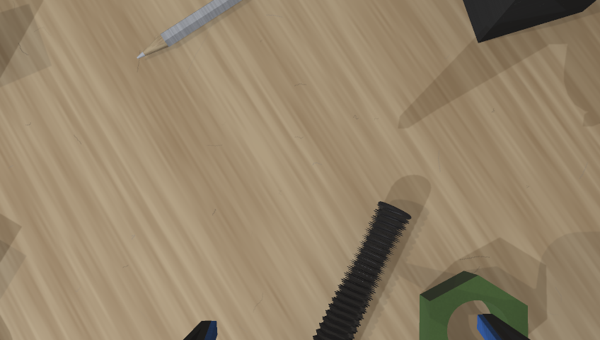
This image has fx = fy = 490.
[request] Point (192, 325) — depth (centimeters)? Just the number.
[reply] 21.9
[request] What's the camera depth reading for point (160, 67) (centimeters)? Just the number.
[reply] 23.3
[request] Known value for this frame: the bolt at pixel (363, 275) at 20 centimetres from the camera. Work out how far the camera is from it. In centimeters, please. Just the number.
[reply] 20
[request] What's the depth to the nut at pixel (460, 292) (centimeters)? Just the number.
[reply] 19.5
